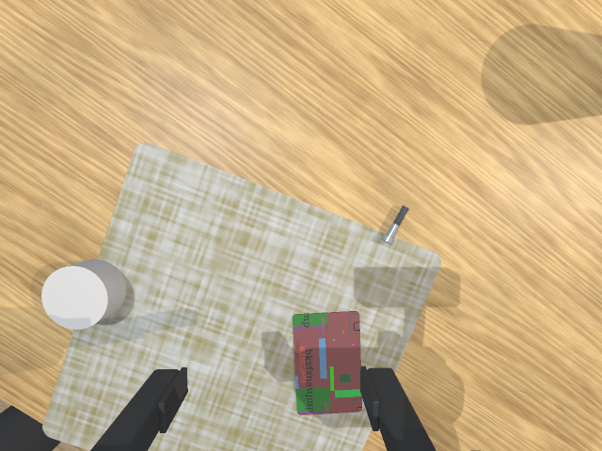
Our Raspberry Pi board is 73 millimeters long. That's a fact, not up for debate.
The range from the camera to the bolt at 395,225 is 229 millimeters.
